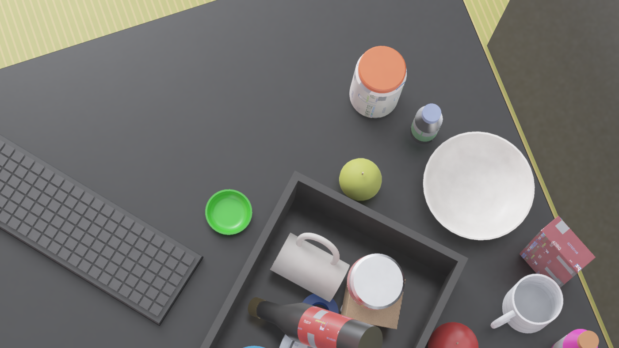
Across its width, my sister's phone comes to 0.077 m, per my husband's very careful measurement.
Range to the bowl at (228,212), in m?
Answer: About 2.38 m
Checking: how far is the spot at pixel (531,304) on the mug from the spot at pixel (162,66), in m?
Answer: About 0.72 m
